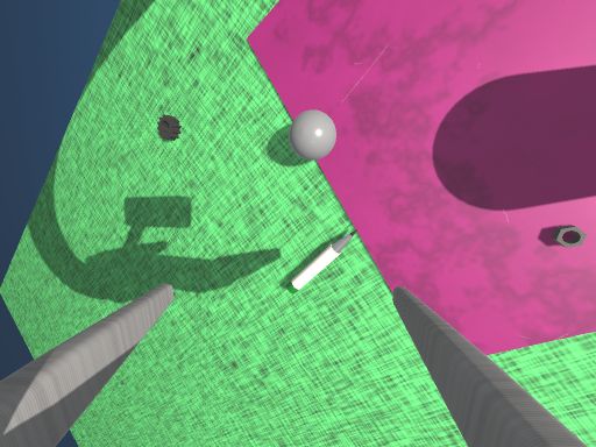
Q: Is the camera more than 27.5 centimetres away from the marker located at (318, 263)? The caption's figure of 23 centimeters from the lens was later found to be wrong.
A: no
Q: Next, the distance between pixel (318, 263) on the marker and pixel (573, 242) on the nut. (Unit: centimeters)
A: ~17.8 centimetres
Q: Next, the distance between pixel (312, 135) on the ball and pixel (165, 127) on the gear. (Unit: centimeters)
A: ~20.8 centimetres
